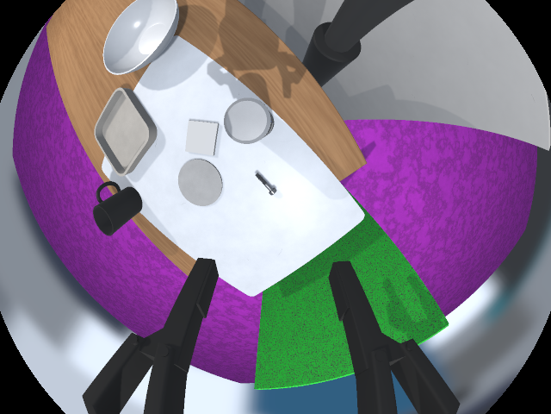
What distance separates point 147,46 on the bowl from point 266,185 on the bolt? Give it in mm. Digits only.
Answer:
417
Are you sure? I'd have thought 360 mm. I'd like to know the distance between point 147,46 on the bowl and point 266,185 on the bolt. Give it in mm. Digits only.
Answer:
417
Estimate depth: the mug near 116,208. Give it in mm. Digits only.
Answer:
286
